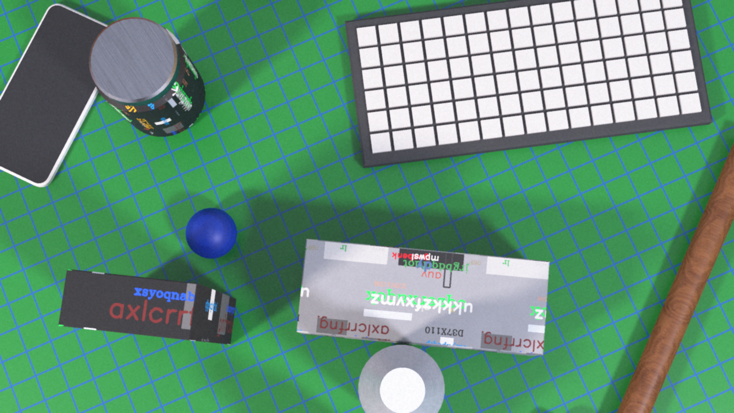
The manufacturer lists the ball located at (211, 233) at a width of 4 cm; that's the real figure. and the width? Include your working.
Physical size: about 4.0 cm (your figure)
So the width is 4.0 cm.
